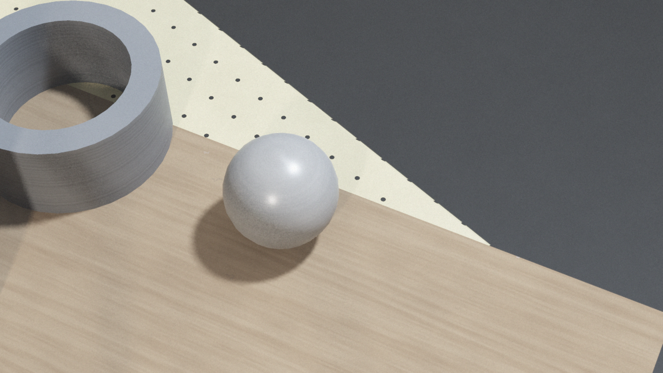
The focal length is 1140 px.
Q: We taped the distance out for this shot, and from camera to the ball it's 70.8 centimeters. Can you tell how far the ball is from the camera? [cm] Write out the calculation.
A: Distance ~ 70.8 cm (from the question)
There's nothing to calculate: the depth is 70.8 cm.
